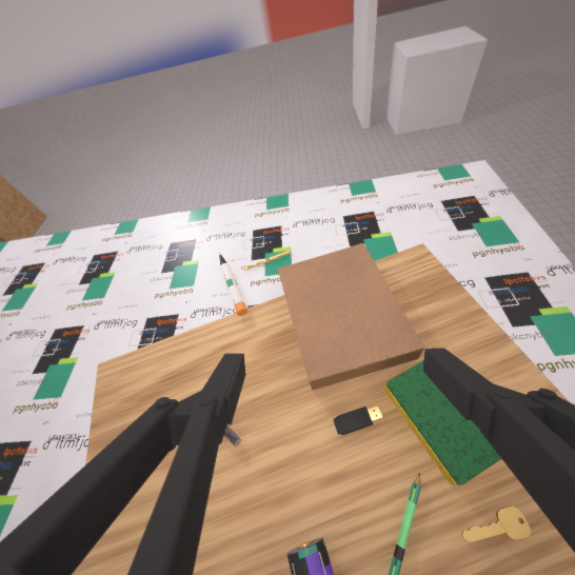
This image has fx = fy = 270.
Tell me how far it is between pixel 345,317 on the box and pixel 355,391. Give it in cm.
8.4 centimeters
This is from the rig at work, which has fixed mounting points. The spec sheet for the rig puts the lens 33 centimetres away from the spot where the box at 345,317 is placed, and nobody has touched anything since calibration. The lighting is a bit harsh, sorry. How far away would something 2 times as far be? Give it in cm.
66 centimeters
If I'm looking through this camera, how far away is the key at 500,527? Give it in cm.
22.8 centimeters
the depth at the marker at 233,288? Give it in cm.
41.2 centimeters
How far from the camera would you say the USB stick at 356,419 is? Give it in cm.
28.9 centimeters
